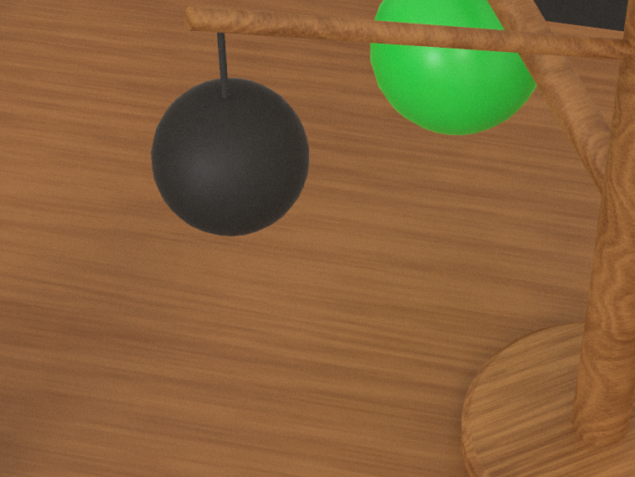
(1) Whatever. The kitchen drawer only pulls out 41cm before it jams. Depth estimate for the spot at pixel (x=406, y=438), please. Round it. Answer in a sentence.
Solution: It's about 67cm away.
